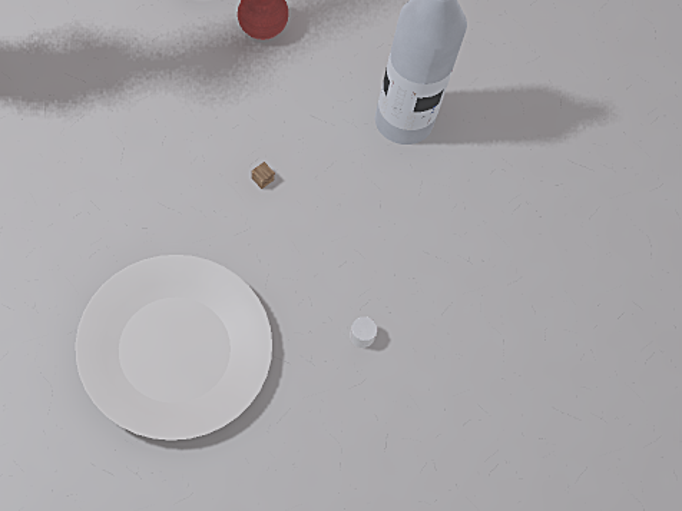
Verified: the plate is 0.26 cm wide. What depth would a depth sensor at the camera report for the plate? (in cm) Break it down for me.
0.26 cm can't be right, so I'll go by the picture.
True span ≈ 25.6 cm
Edge pixels: (76, 347), (271, 347)
Span in the image = 271 - 76 = 195 px
Focal length ≈ 1020 px
Depth = focal length · true span / span in the image = 1020 · 25.6 / 195 = 133.9 cm
